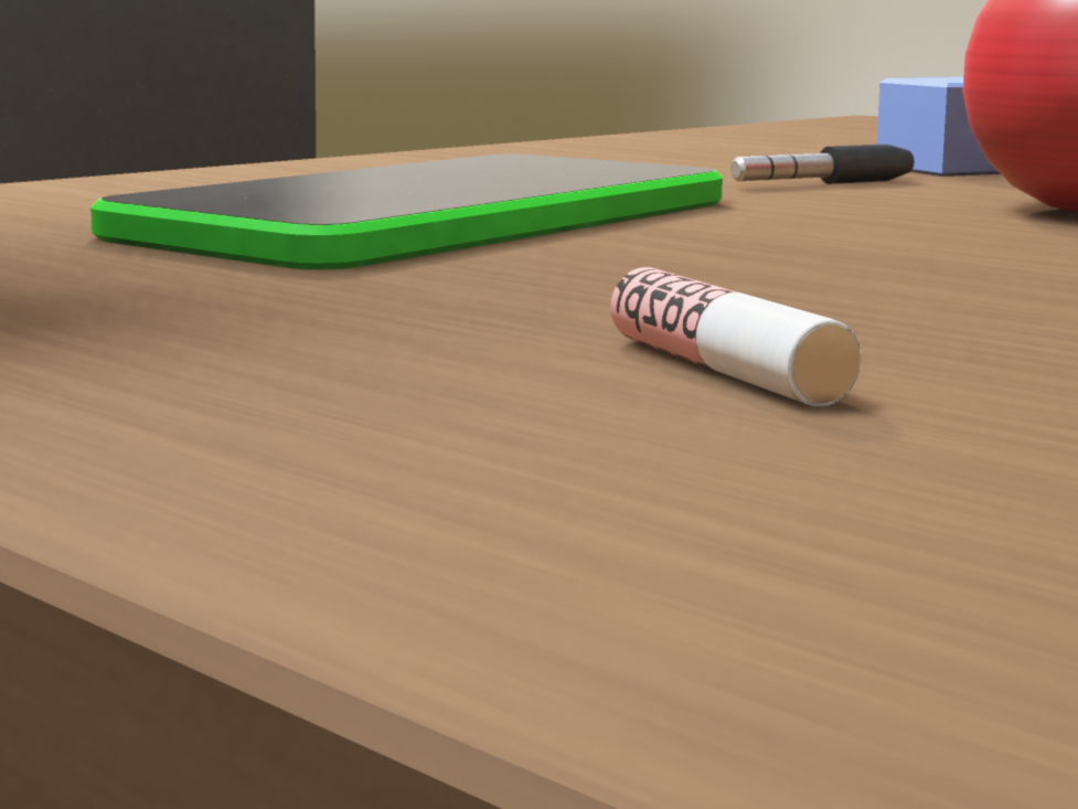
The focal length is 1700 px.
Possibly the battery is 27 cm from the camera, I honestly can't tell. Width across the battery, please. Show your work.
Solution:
Depth ~ 21.3 cm
Edge pixels: (723, 372), (748, 296)
Span in pixels = sqrt((748 - 723)**2 + (372 - 296)**2) = 80 px
Actual span = depth * span in pixels / focal length = 21.3 * 80 / 1700 = 1.0 cm
